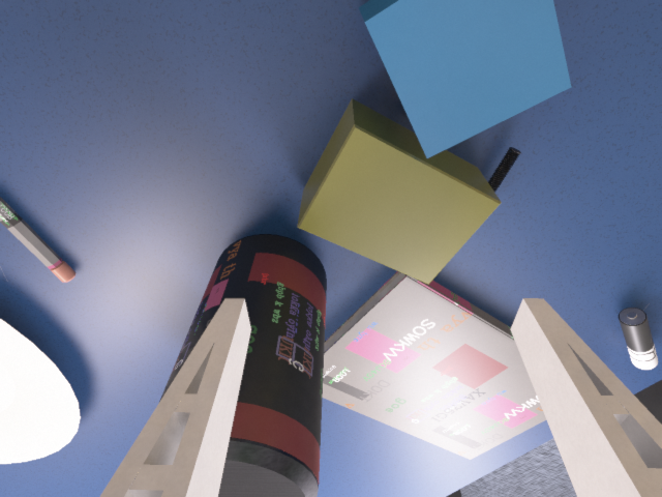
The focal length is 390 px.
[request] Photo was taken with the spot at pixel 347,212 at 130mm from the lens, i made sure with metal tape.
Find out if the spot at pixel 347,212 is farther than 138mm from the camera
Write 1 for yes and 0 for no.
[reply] 0
